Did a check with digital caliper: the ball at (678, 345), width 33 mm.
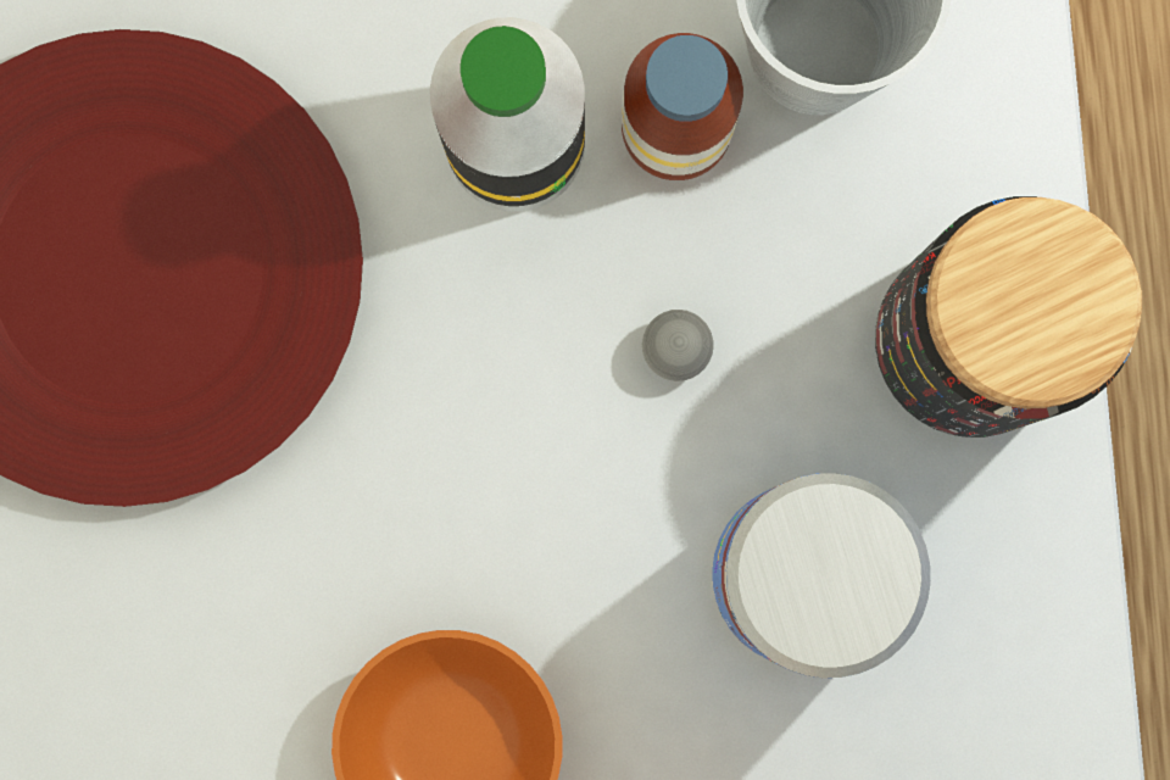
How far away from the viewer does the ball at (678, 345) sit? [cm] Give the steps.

True size = 3.3 cm (given)
Endpoints: (642, 345), (713, 345)
Size in pixels = 713 − 642 = 71 px
Focal length ≈ 2420 px
Depth = focal length × true size ÷ size in pixels = 2420 × 3.3 ÷ 71 = 112.5 cm
